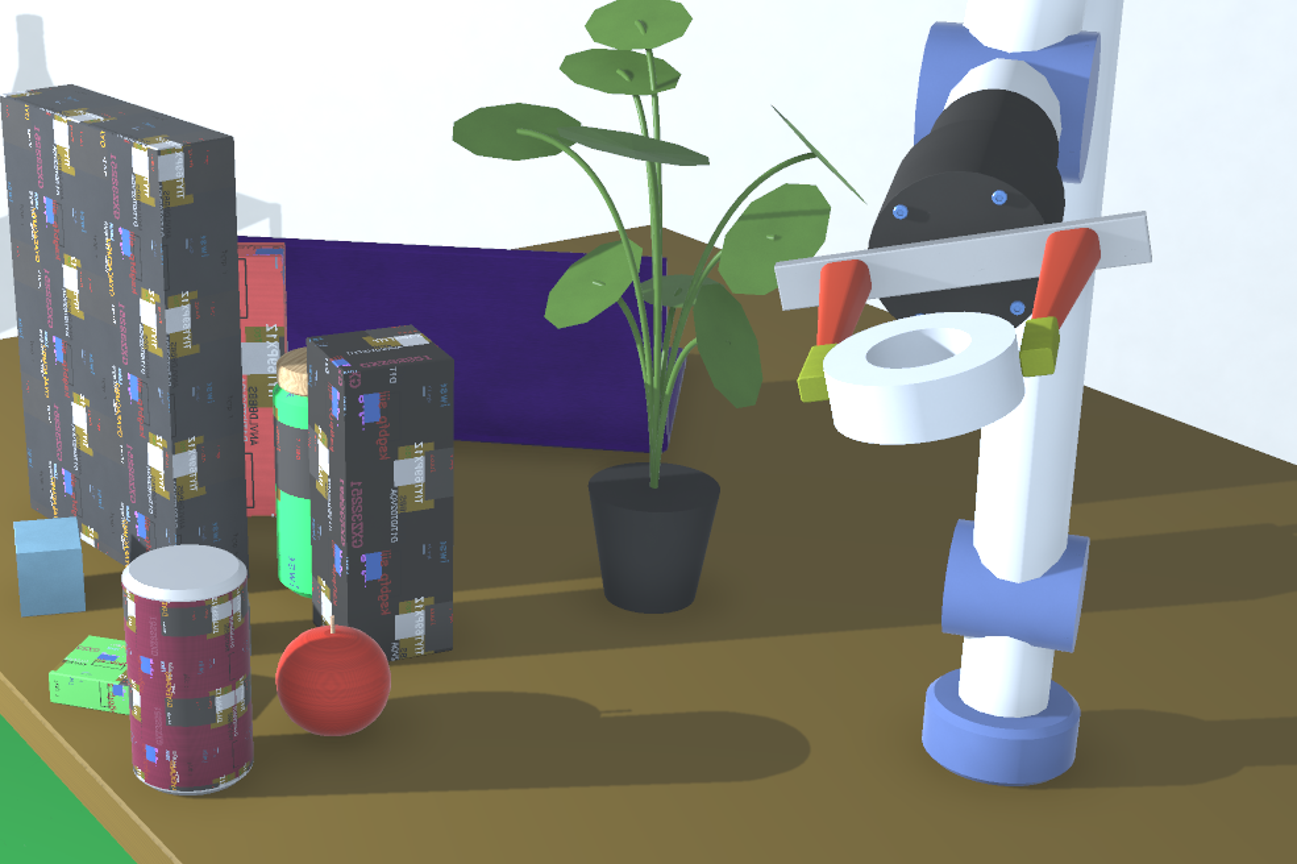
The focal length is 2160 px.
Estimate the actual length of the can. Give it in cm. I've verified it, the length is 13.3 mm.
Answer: That 13.3 mm doesn't fit this picture. I'd estimate 13.3 cm.
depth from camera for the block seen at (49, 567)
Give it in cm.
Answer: 135.4 cm
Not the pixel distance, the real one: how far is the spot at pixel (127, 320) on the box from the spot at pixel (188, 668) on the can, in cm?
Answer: 30.7 cm
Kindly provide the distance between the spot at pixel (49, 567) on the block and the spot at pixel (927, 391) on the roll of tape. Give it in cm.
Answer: 82.5 cm
